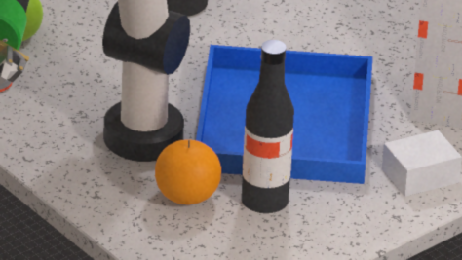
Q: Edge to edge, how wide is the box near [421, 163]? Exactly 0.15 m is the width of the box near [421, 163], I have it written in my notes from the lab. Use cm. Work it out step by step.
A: True size ≈ 15.0 cm (as stated)
So the width is 15.0 cm.
